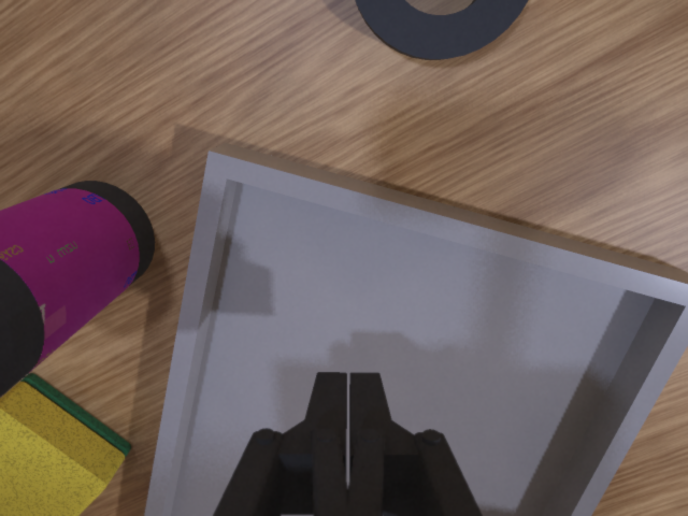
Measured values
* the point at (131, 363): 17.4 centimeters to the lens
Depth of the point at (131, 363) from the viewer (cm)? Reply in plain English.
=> The stated value is 17.4 centimeters.
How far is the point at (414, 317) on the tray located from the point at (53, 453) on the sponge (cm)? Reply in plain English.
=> It comes to 11.8 centimeters.
